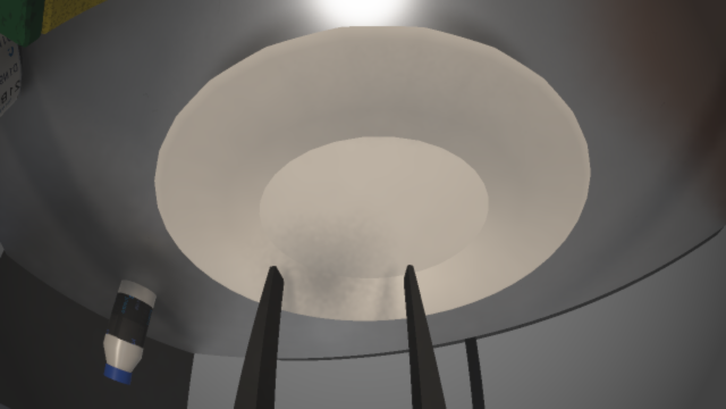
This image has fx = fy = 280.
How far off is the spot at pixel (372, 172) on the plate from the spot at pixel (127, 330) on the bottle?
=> approx. 27.9 cm
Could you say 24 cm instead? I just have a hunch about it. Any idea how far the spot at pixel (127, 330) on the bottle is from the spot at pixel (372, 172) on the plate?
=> approx. 27.9 cm
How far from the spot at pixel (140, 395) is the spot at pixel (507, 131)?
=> approx. 87.9 cm
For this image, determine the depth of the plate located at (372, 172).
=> approx. 10.1 cm
